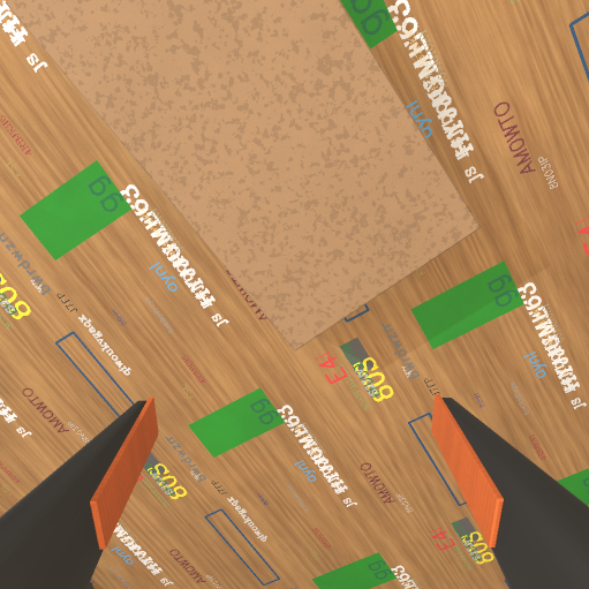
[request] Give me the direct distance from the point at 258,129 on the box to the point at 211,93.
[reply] ~24mm
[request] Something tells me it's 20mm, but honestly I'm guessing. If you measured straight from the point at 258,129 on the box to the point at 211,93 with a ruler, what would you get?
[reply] ~24mm
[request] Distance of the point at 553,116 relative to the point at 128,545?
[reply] ~384mm
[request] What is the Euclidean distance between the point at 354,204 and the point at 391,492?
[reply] ~207mm
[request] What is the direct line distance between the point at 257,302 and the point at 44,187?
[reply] ~133mm
